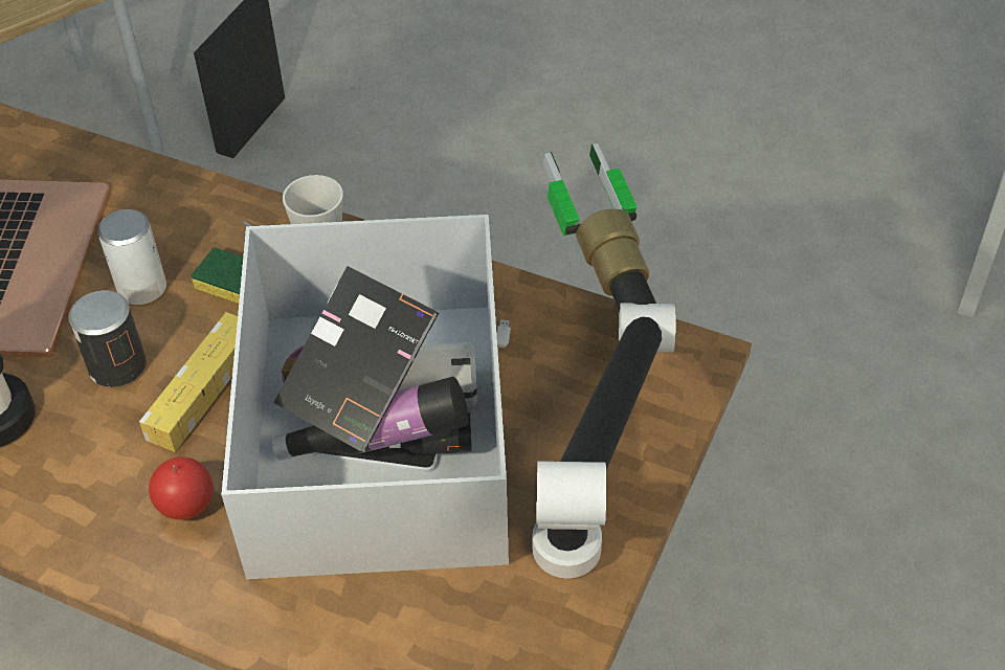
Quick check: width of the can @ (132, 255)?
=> 0.07 m
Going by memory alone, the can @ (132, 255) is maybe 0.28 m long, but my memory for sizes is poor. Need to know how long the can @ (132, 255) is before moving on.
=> 0.13 m
